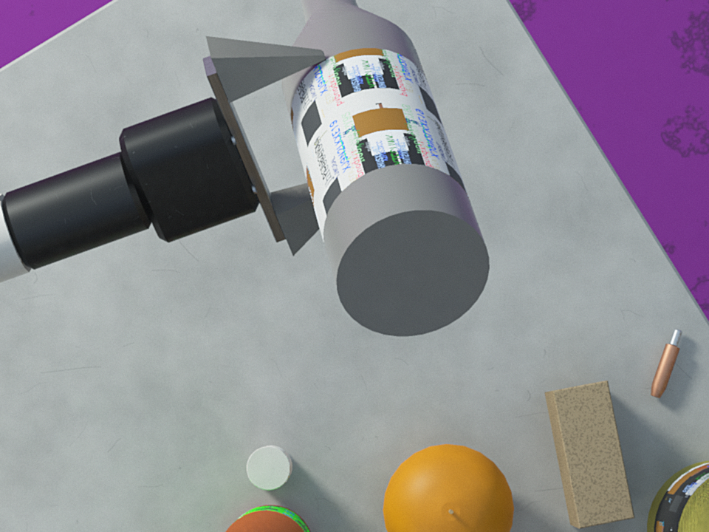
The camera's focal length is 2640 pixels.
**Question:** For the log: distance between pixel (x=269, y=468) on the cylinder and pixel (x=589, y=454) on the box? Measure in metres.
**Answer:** Around 0.2 m.

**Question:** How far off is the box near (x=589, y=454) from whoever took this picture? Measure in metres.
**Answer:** Around 1.61 m.

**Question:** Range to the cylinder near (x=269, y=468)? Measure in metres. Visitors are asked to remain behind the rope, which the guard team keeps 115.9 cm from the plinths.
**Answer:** Around 1.62 m.

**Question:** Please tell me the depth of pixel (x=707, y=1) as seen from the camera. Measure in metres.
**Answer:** Around 2.31 m.

